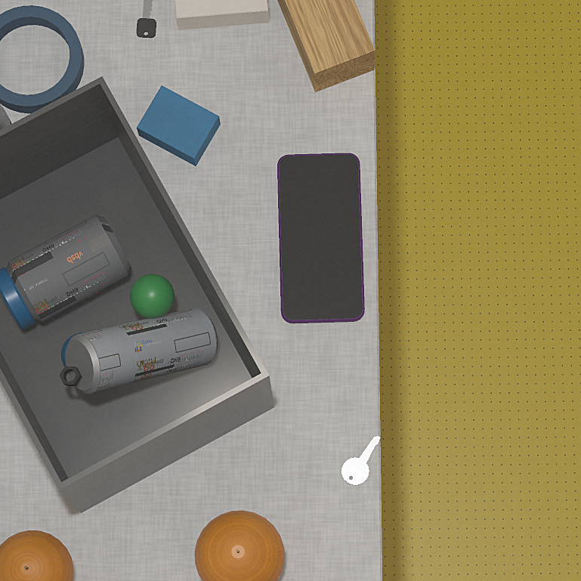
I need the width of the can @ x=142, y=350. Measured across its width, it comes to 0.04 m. That's given as 0.04 m.
